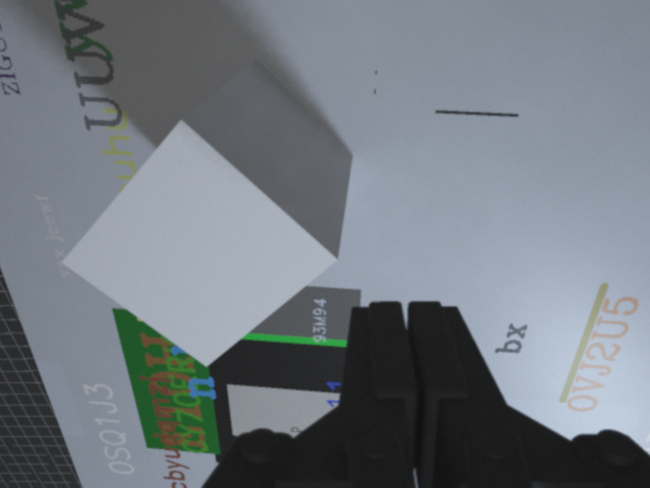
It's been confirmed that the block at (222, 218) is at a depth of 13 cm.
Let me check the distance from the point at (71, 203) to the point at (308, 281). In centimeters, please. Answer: around 15 cm
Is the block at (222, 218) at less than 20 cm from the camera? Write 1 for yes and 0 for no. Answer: 1
